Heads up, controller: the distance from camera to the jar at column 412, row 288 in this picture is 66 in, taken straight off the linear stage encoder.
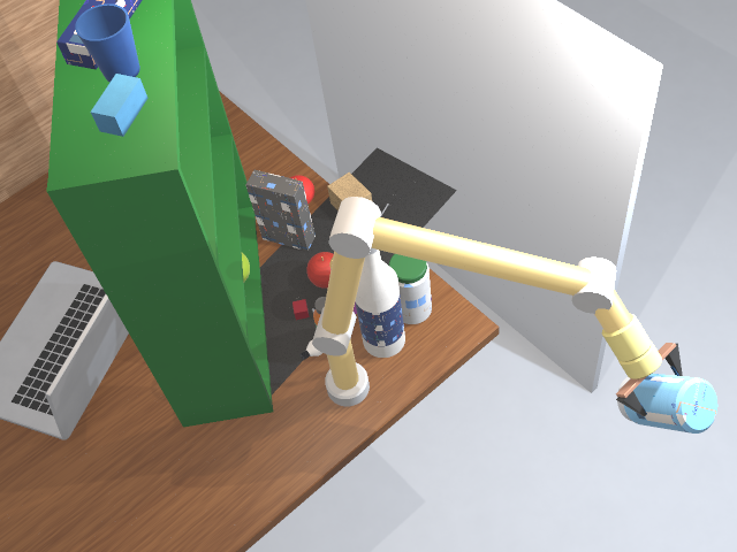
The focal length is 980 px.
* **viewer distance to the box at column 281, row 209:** 71.1 in
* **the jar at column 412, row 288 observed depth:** 66 in
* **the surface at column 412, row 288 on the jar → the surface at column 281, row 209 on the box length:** 12 in
